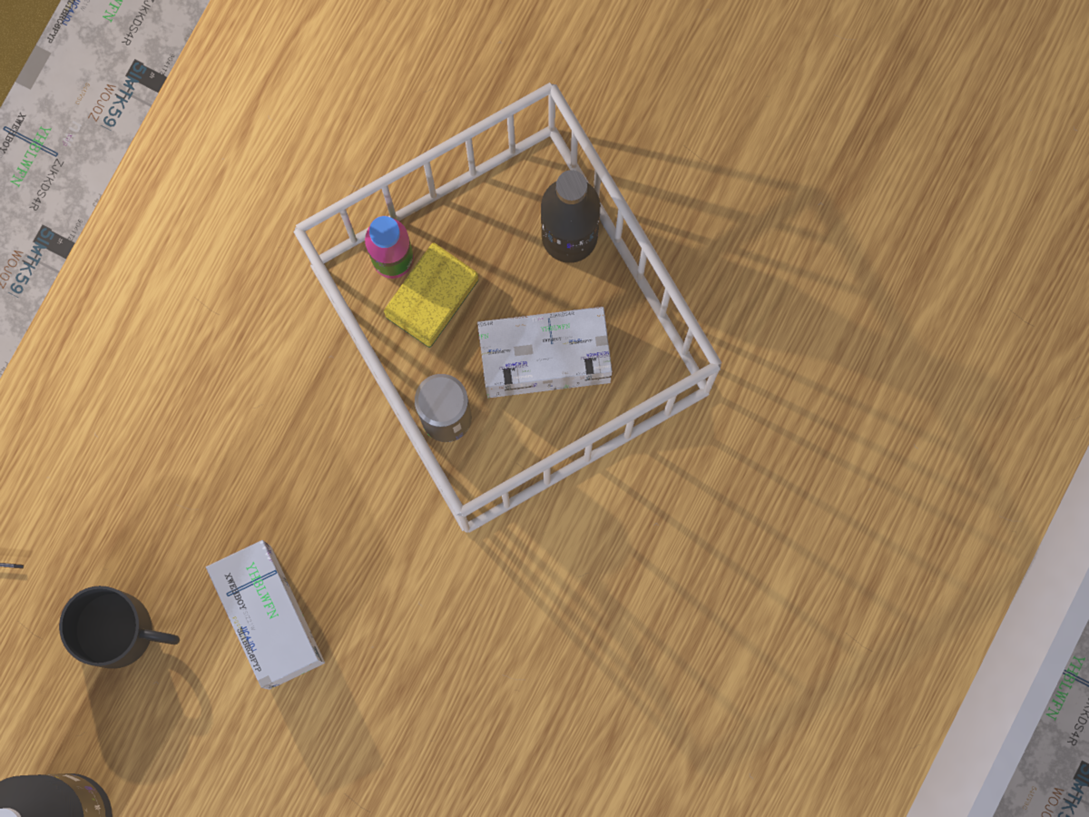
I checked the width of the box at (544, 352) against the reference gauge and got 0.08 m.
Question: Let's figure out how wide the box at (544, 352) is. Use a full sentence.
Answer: The true width of the box at (544, 352) is 0.08 m.

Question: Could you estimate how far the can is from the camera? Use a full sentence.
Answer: Measured from the camera, the can is 2.43 m away.

